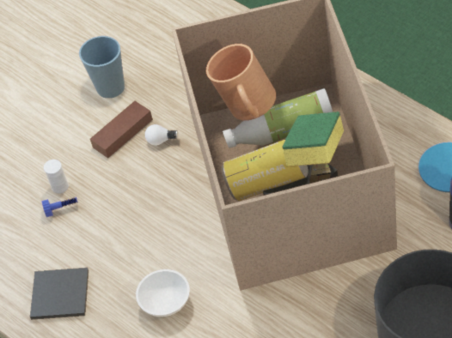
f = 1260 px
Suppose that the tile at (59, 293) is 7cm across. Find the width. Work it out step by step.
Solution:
True span = 7.0 cm (your figure)
So the width is 7.0 cm.
